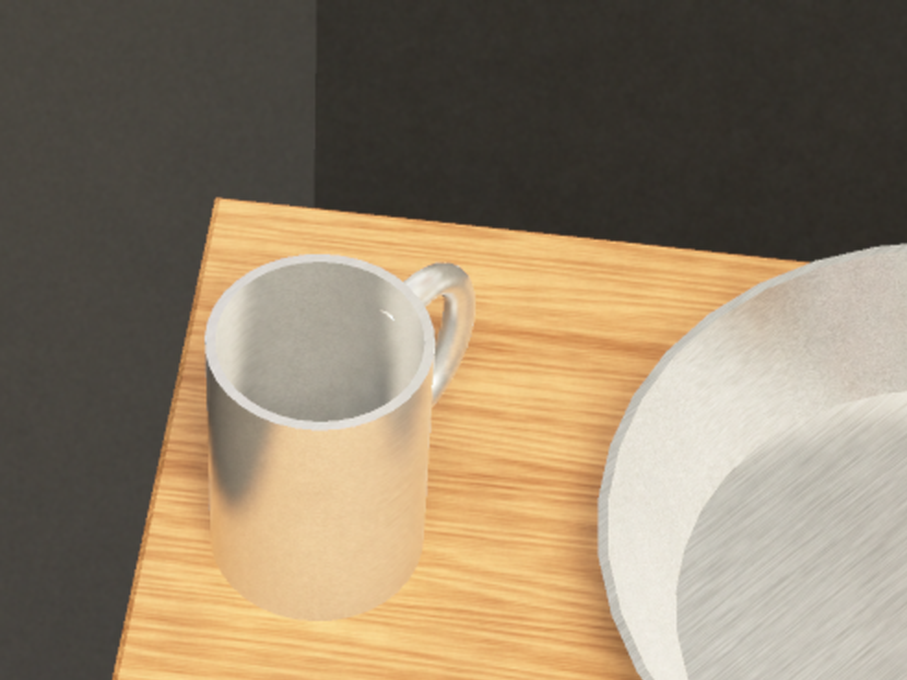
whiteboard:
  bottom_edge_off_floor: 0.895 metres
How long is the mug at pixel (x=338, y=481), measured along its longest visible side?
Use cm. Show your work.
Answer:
Depth ≈ 97.5 cm
Edge pixels: (320, 619), (344, 257)
Span in pixels = √((344 - 320)² + (619 - 257)²) = 363 px
Focal length ≈ 3270 px
Actual span = depth × span in pixels / focal length = 97.5 × 363 / 3270 = 10.8 cm
